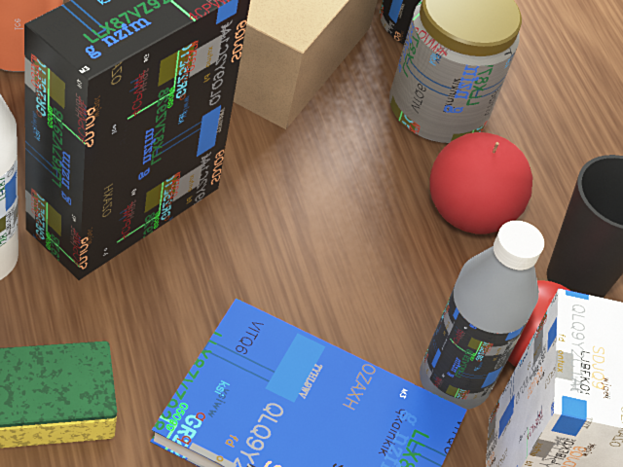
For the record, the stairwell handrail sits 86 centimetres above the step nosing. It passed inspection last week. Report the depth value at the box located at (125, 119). Around 87 centimetres.
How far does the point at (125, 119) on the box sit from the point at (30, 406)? Around 20 centimetres.
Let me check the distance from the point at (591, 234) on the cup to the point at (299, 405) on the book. Around 25 centimetres.
